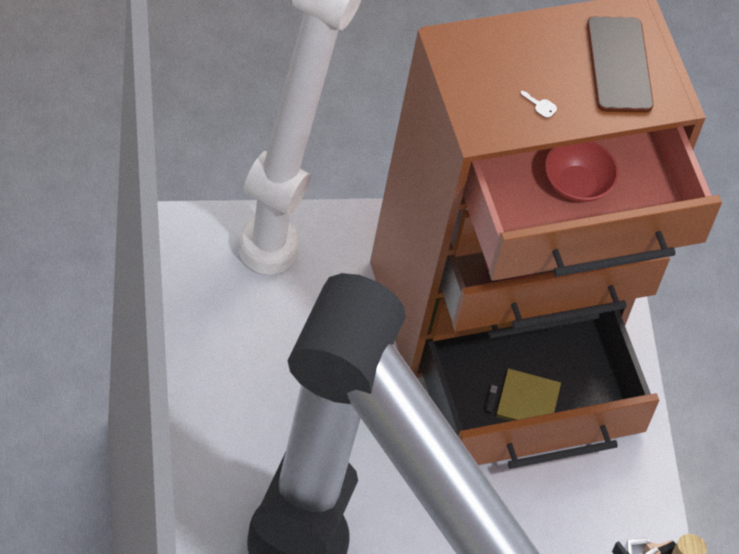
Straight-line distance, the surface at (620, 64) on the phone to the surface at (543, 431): 54 cm.
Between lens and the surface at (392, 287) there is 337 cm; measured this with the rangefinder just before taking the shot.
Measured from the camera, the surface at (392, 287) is 337 cm away.
